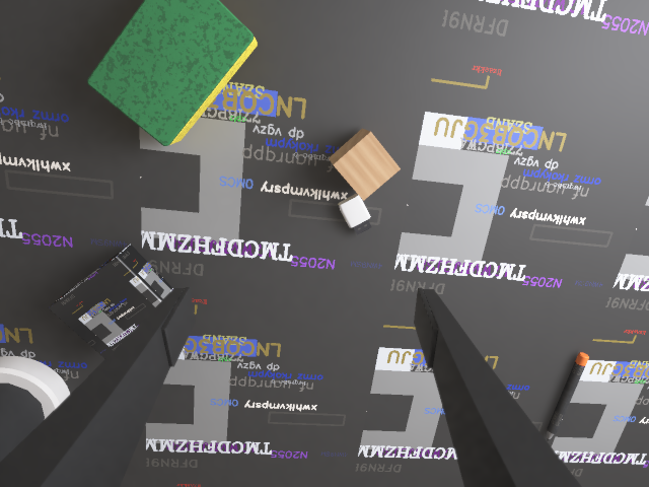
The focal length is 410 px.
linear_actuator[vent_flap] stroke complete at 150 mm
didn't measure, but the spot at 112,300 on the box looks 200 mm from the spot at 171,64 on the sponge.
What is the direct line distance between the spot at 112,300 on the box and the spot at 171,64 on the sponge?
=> 186 mm
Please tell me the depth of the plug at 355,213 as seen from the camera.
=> About 338 mm from the camera.
